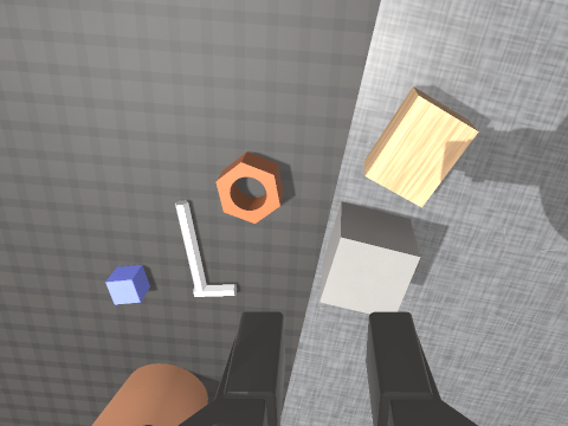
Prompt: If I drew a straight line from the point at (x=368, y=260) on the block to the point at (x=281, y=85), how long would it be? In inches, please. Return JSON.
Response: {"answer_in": 4}

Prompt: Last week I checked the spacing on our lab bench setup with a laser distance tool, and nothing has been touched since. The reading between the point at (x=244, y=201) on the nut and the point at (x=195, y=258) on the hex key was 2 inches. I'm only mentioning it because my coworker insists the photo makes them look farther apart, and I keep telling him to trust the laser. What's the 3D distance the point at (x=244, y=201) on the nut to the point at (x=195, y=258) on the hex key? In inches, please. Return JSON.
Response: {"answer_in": 2}

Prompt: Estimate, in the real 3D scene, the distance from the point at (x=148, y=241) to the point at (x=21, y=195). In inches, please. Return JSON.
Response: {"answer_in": 3}

